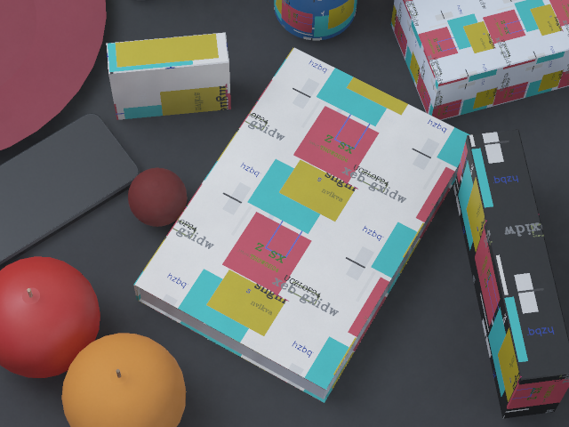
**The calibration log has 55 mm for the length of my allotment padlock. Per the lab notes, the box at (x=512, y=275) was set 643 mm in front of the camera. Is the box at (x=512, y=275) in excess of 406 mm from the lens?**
Yes

